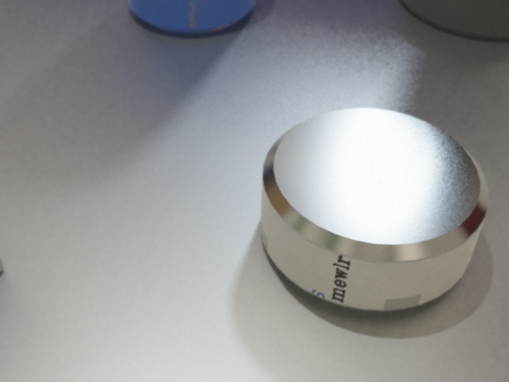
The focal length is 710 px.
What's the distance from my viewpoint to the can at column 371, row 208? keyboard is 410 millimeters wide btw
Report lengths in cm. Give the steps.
Actual size ≈ 8.1 cm
Edge pixels: (262, 173), (475, 244)
Apparent size = √((475 - 262)² + (244 - 173)²) = 225 px
Distance = focal length · actual size / apparent size = 710 · 8.1 / 225 = 25.6 cm
